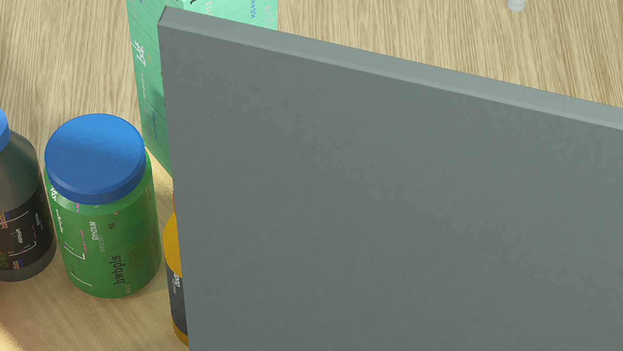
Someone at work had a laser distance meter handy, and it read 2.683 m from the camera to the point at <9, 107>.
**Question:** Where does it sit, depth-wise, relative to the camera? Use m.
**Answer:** That's given as 2.683 m.

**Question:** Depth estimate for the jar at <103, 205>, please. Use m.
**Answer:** Depth: 1.052 m.

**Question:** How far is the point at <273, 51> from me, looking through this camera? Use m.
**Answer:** That's 0.537 m.

